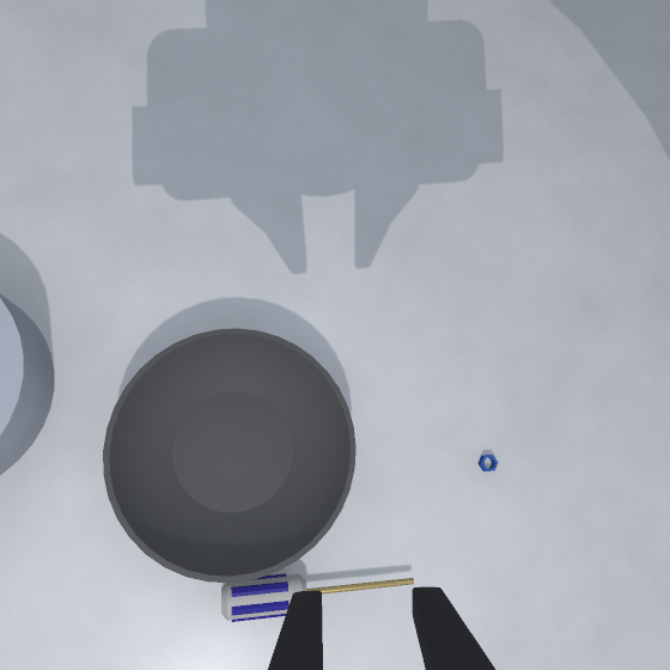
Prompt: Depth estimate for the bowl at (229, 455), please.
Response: 30.9 cm

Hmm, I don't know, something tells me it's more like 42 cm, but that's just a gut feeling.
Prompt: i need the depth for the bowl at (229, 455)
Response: 30.9 cm

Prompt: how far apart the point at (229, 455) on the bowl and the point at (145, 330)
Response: 8.7 cm

